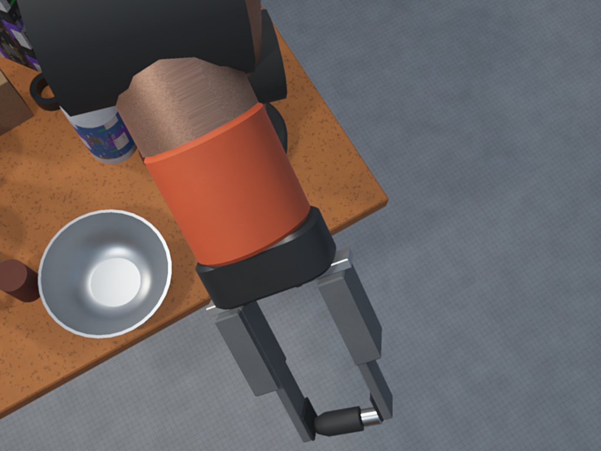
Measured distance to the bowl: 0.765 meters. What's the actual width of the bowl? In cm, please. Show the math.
Depth = 76.5 cm (from the question)
Edges: (42, 299), (167, 248)
Apparent size = √((167 - 42)² + (299 - 248)²) = 135 px
Focal length ≈ 670 px
True size = depth × apparent size / focal length = 76.5 × 135 / 670 = 15.4 cm
